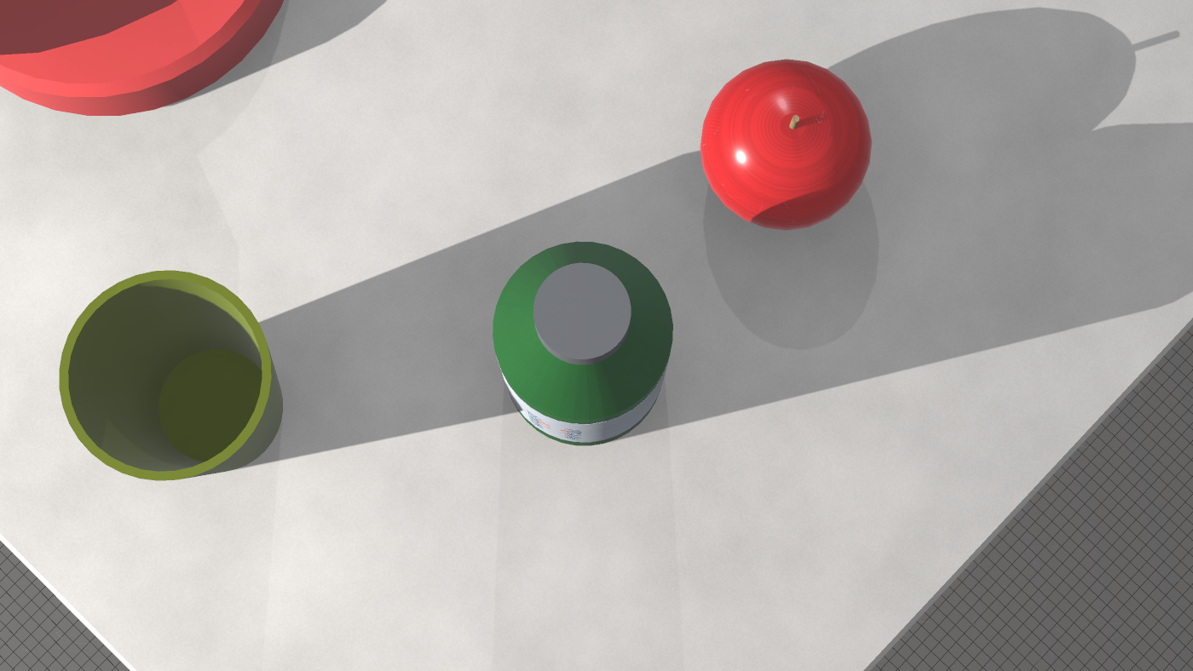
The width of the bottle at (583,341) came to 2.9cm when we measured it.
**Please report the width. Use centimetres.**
2.9 centimeters

